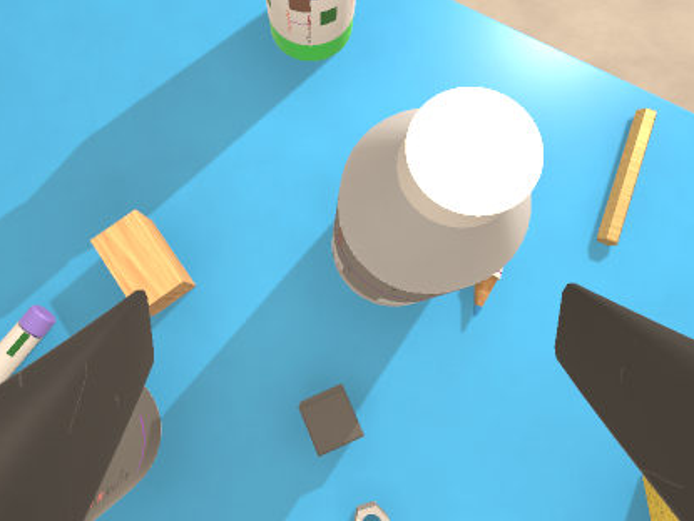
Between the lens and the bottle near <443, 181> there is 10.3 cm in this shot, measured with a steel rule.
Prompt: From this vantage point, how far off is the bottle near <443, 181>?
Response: 10.3 cm

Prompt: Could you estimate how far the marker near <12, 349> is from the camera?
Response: around 19.4 cm

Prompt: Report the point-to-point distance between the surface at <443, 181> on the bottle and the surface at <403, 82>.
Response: around 14.2 cm

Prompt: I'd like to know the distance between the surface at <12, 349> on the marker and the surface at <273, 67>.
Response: around 15.9 cm

